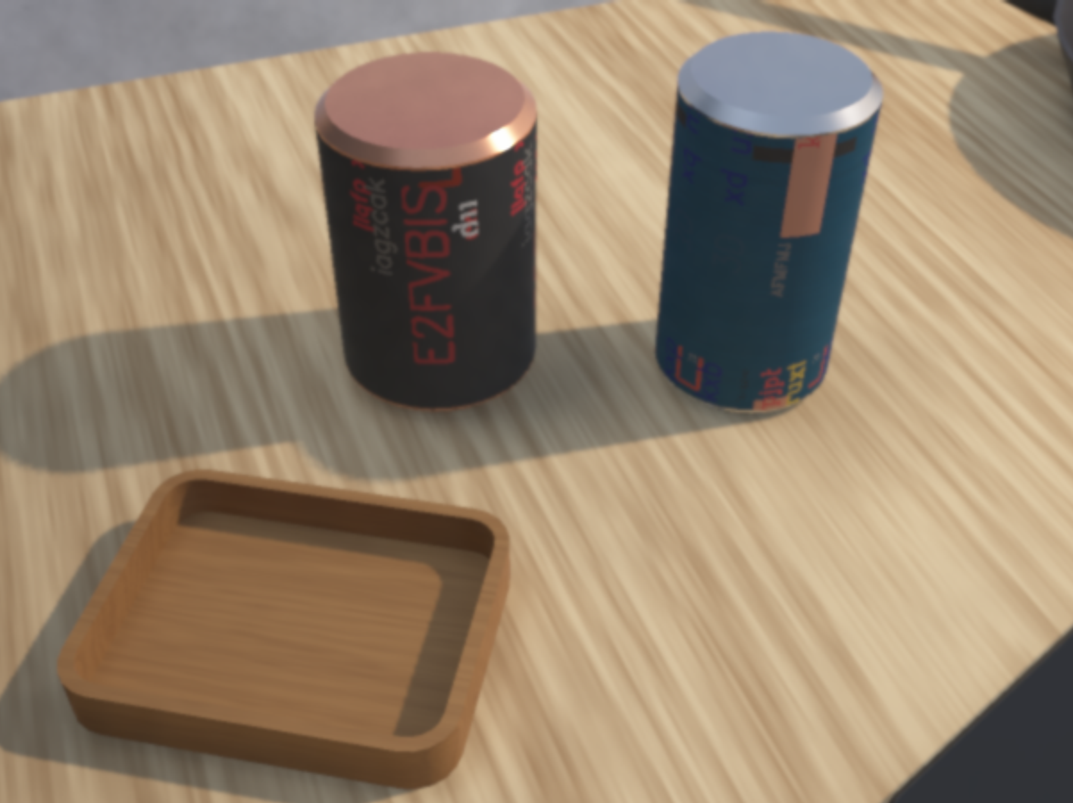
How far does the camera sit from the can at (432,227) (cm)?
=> 41.8 cm
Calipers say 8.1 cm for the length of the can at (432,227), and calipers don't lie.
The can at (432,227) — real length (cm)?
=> 8.1 cm
